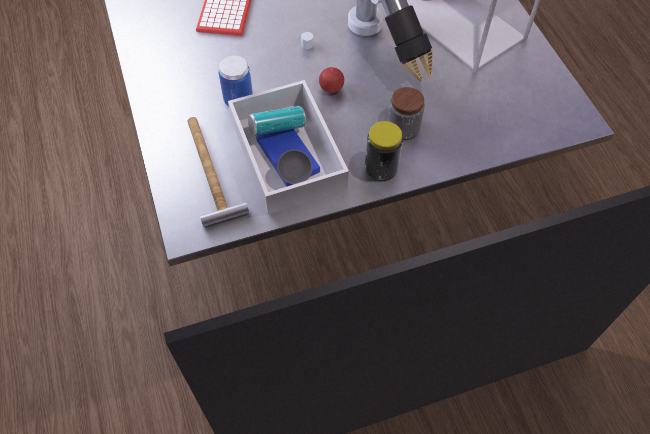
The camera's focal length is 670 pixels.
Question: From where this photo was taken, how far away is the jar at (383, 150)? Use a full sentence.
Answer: The camera is separated from the jar at (383, 150) by 151.3 centimetres.

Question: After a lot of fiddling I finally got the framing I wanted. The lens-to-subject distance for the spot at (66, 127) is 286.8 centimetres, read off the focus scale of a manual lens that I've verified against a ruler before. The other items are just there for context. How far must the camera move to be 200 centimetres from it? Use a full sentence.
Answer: That would be 86.8 centimetres.

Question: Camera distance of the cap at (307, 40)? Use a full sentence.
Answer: The distance from the camera to the cap at (307, 40) is 198.4 centimetres.

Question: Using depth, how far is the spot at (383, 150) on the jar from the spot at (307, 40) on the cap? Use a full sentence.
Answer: Measured point to point, the spot at (383, 150) on the jar and the spot at (307, 40) on the cap are 52.7 centimetres apart.

